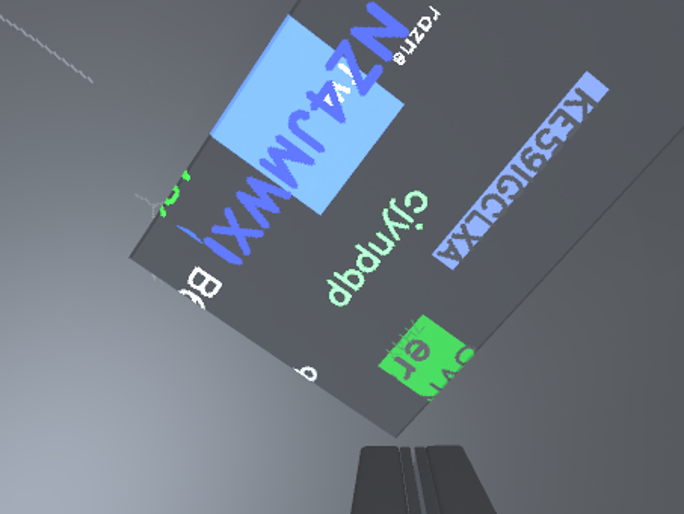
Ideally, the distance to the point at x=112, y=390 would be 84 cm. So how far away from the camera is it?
23.9 cm

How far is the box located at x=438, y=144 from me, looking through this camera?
16.9 cm

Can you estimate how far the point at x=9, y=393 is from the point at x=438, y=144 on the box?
16.1 cm

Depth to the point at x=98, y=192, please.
21.7 cm

